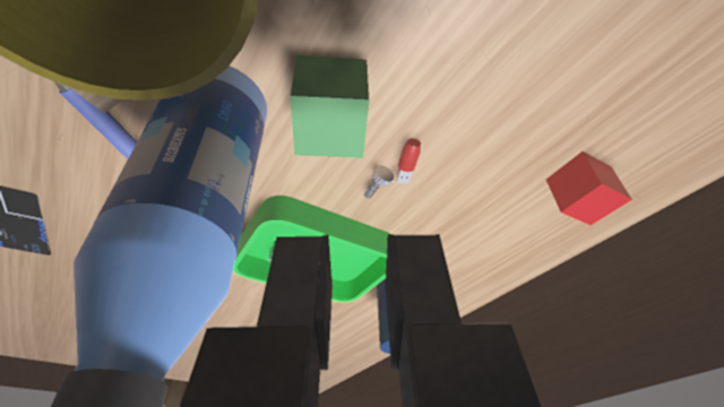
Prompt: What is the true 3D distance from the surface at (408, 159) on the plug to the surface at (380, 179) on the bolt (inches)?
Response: 0.9 inches

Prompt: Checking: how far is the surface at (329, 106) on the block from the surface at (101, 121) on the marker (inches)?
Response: 5.3 inches

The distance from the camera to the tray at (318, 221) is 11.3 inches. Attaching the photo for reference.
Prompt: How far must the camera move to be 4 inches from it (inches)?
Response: 7.3 inches

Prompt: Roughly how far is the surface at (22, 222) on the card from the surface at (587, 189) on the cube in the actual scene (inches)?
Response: 16 inches

